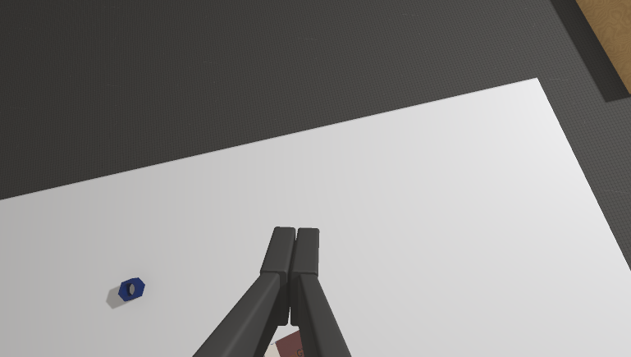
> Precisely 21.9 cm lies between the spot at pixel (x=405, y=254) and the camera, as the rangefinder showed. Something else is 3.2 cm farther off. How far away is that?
That would be 25.1 cm.
